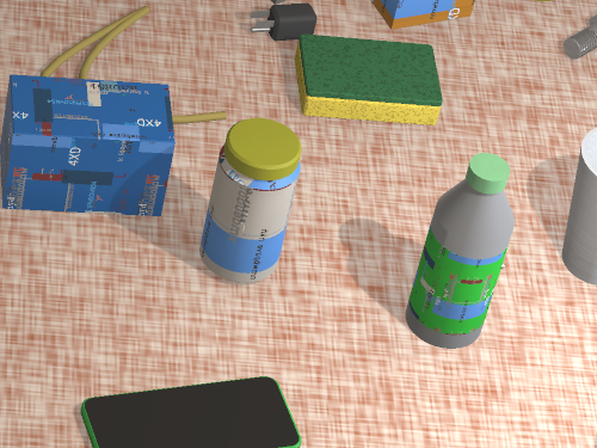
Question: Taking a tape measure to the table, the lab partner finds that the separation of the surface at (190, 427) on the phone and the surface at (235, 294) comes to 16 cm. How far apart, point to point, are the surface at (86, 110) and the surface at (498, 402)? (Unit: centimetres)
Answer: 40

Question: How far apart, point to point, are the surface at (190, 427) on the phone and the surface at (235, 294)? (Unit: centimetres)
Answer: 16

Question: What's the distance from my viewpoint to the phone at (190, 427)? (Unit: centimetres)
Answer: 204

